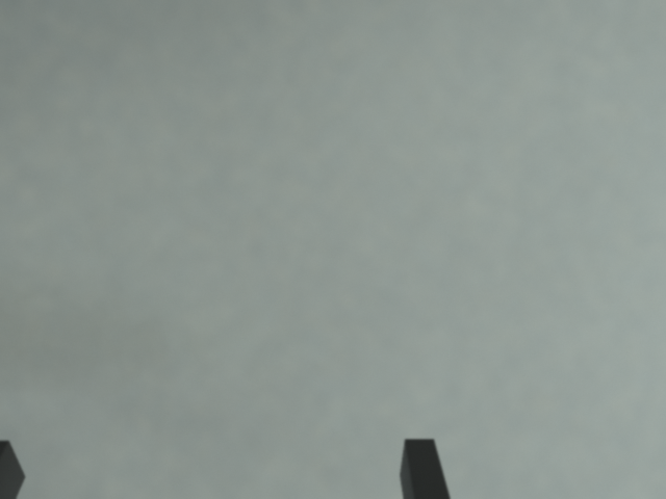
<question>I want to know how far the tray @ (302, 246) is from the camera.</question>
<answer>11 cm</answer>
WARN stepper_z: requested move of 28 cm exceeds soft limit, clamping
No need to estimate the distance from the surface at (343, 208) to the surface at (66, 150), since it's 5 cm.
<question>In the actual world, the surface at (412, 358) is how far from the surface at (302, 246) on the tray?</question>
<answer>4 cm</answer>
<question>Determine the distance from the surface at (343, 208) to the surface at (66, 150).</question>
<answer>5 cm</answer>
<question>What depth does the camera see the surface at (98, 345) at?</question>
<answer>12 cm</answer>
